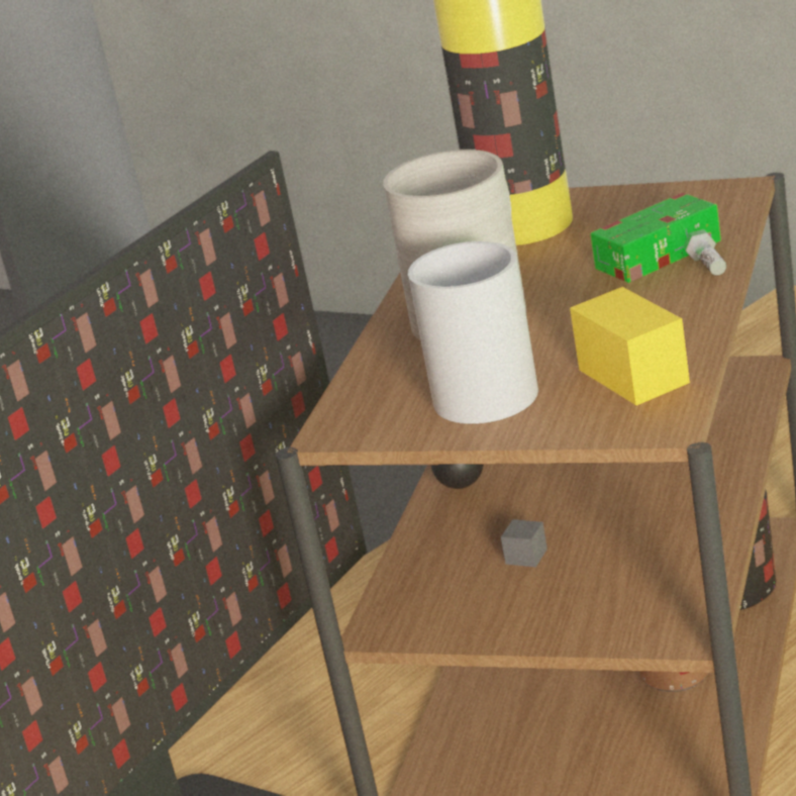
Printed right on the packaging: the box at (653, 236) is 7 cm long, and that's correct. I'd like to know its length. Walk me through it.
True size = 7.0 cm (as stated)
No estimate is needed, so the answer is 7.0 cm.
